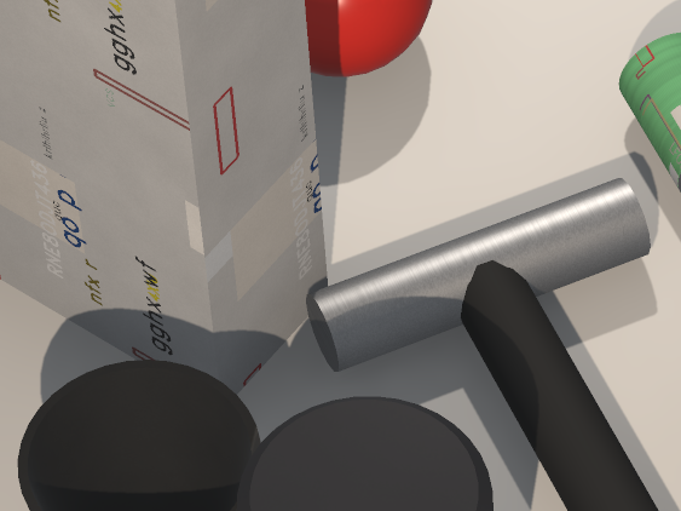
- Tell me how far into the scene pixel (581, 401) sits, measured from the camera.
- 1.5 metres
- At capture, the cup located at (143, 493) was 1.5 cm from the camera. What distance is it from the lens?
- Roughly 1.5 metres. The 1.5 cm figure must have the wrong number or unit.
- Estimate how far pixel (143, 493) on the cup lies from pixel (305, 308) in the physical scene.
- 0.1 metres
